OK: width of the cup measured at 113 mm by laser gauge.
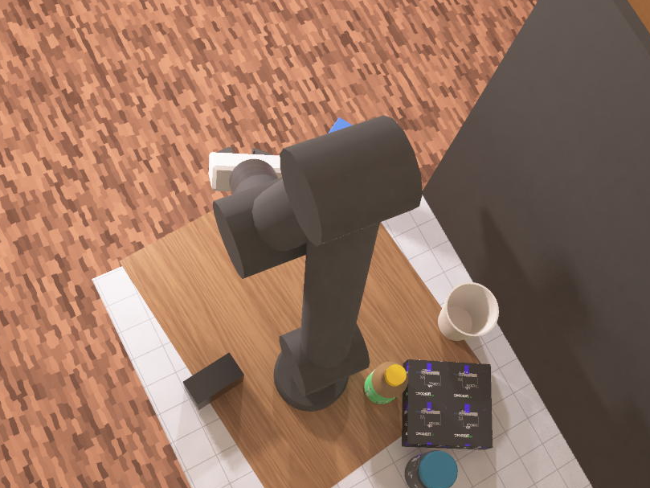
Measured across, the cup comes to 113 mm.
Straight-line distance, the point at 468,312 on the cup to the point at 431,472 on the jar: 353 mm.
